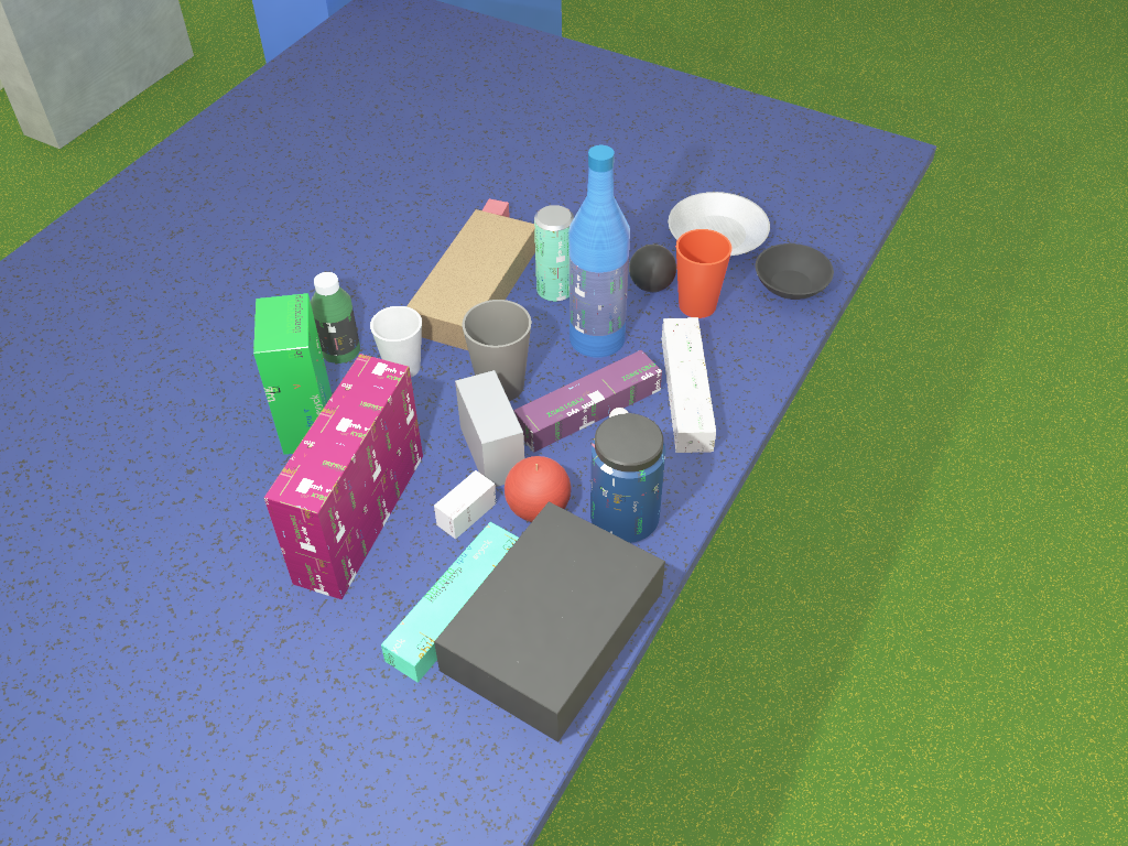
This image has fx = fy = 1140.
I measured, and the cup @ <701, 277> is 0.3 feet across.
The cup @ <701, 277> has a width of 0.3 feet.
